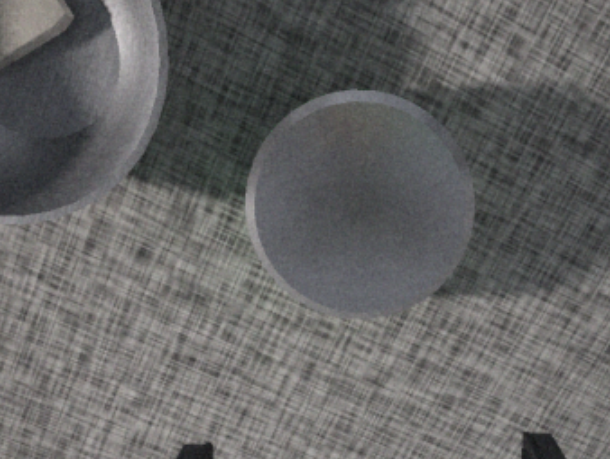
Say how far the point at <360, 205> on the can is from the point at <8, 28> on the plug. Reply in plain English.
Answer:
14.3 centimeters
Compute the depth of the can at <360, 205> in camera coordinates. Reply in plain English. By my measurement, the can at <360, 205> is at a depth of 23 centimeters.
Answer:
Using the given value, 23 centimeters.
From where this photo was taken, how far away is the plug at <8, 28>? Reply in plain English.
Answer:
The camera is 25.3 centimeters from the plug at <8, 28>.
